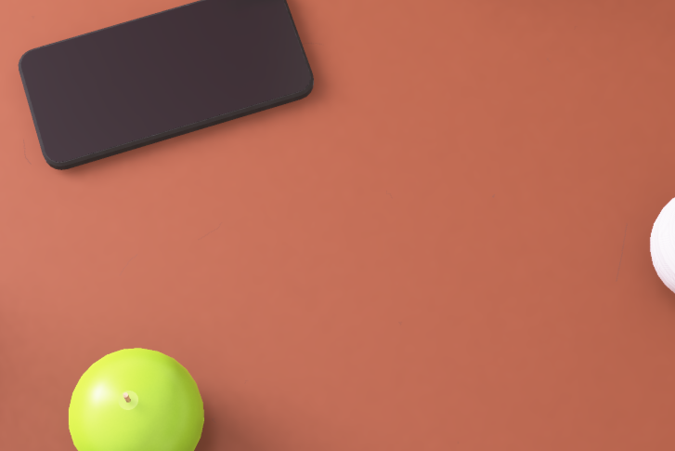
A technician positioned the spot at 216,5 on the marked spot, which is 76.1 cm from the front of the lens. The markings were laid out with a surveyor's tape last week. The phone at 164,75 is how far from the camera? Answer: roughly 74.6 cm
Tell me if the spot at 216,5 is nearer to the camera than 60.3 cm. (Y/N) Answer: N
